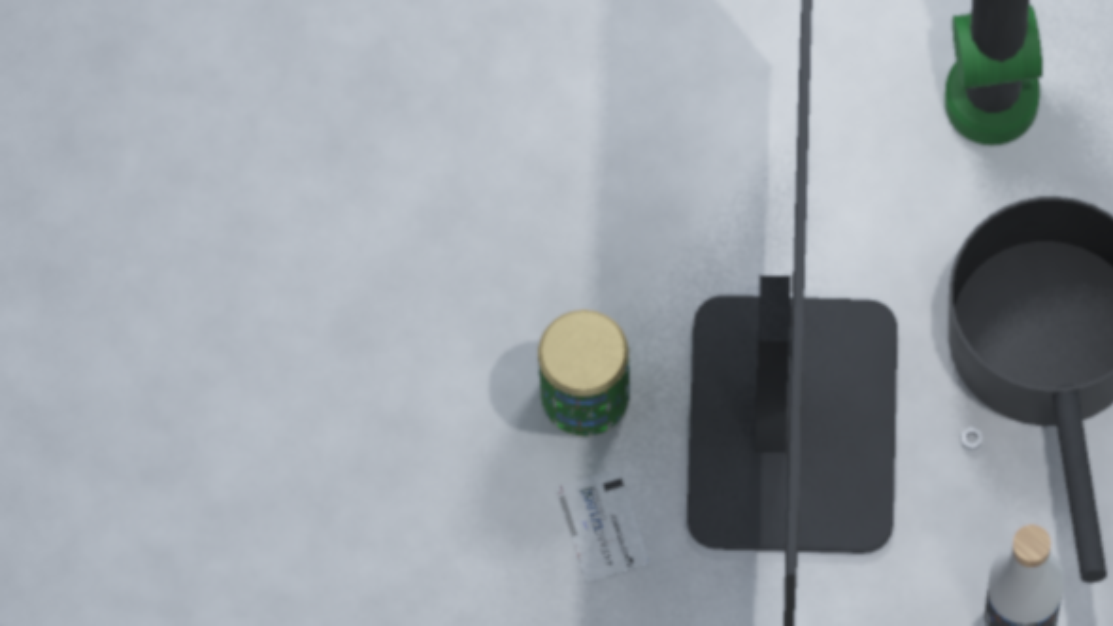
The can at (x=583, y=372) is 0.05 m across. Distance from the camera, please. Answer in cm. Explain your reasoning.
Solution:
Actual span ≈ 5.0 cm, as given
Edge pixels: (540, 373), (629, 373)
Span in pixels = 629 - 540 = 89 px
Focal length ≈ 6560 px
Distance = focal length · actual span / span in pixels = 6560 · 5.0 / 89 = 368.5 cm
